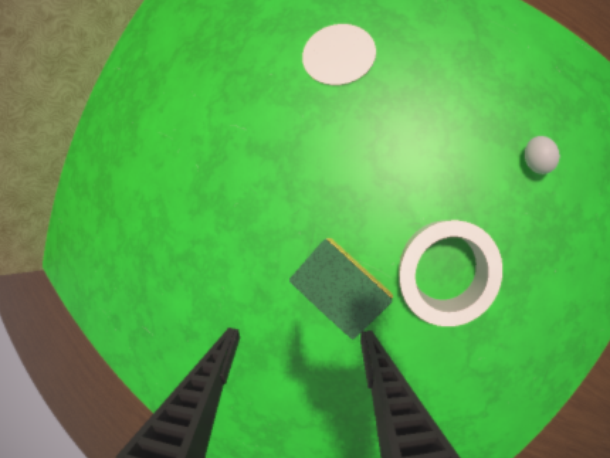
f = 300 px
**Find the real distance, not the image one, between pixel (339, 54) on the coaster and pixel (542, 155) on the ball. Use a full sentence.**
A straight line from pixel (339, 54) on the coaster to pixel (542, 155) on the ball would be 268 mm long.

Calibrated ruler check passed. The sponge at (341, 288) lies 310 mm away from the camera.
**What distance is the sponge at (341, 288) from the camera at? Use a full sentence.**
Relative to the camera, the sponge at (341, 288) sits at a depth of 310 mm.

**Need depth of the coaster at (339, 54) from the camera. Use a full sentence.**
The camera sees the coaster at (339, 54) at a depth of 323 mm.

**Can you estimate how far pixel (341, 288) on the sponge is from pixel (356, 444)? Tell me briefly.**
Straight-line distance, pixel (341, 288) on the sponge to pixel (356, 444): 244 mm.

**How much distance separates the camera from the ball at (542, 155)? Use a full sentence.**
The range from the camera to the ball at (542, 155) is 228 mm.

